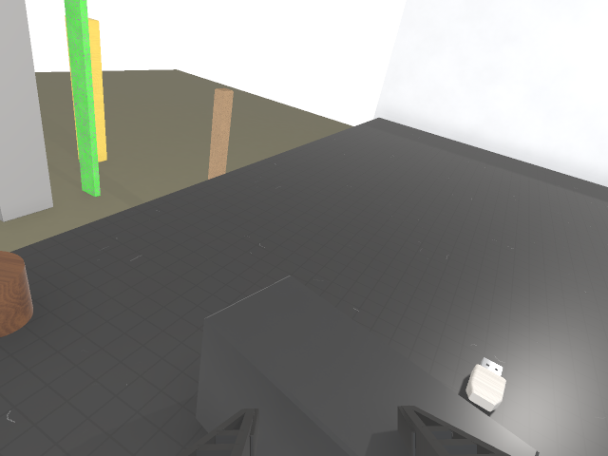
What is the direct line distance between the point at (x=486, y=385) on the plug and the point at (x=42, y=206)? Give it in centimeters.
219.9 centimeters
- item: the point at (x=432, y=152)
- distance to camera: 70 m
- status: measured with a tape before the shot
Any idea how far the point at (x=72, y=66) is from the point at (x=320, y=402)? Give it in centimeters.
219.8 centimeters
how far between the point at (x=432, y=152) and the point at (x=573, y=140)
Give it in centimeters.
27.7 centimeters
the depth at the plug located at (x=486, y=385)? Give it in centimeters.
22.2 centimeters
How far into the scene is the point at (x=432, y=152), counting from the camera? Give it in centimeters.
Roughly 69.9 centimeters. The 70 m figure must have the wrong number or unit.
